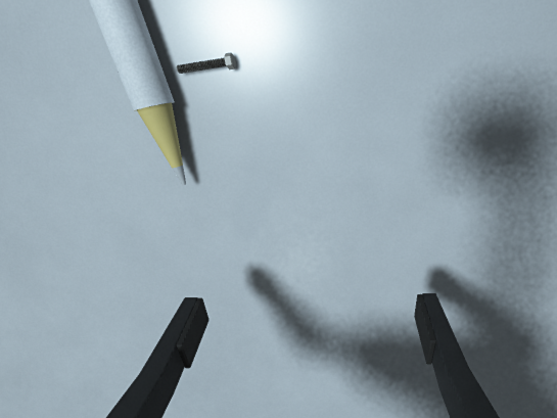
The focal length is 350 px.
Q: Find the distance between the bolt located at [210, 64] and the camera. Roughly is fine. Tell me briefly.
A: About 13 cm from the camera.
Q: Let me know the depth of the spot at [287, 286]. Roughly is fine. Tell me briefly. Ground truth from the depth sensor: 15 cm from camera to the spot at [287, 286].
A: It's 15 cm, as stated.
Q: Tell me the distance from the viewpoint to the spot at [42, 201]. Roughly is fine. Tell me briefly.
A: Depth: 16 cm.
